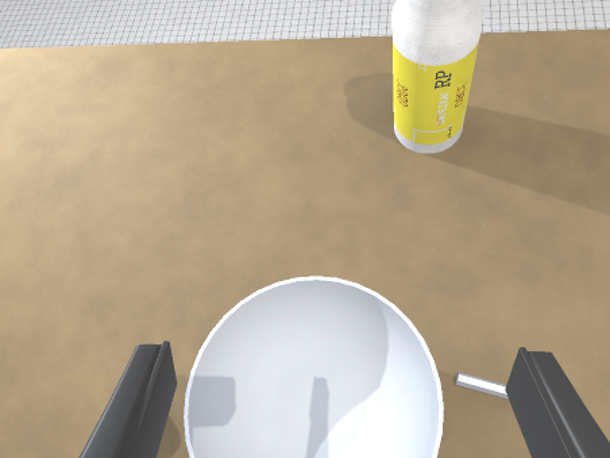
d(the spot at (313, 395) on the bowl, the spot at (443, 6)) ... 29.8cm
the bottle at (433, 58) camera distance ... 36.4cm
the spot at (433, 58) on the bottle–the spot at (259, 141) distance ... 20.7cm
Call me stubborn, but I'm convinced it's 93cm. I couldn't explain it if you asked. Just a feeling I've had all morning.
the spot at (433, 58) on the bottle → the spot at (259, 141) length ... 20.7cm
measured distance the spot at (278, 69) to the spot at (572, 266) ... 34.9cm
